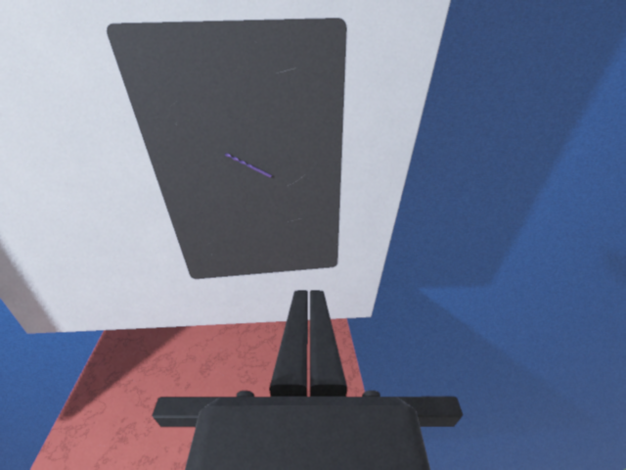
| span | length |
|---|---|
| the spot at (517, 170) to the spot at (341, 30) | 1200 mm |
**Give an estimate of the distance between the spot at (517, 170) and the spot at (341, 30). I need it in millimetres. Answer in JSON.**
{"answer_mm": 1200}

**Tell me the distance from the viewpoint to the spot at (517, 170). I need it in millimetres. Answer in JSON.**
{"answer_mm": 1227}

